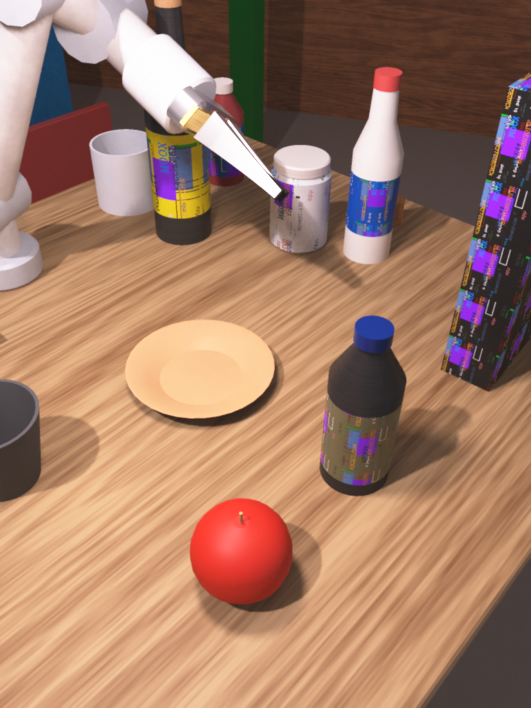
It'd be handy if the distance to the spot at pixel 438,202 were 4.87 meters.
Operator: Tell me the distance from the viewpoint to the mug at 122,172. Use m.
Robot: About 0.933 meters
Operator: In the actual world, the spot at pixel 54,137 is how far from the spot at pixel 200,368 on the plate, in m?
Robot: About 2.433 meters
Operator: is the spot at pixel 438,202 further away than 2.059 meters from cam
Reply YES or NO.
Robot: YES
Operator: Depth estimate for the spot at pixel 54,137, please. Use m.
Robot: About 2.843 meters
